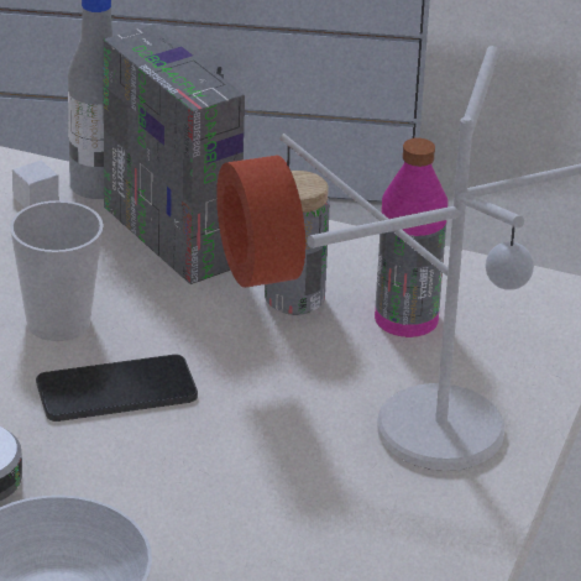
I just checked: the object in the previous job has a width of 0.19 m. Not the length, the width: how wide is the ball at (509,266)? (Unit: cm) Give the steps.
Depth ≈ 196.0 cm
Opposite edges: (486, 266), (533, 266)
Span in pixels = 533 - 486 = 47 px
Focal length ≈ 2400 px
True span = depth · span in pixels / focal length = 196.0 · 47 / 2400 = 3.8 cm
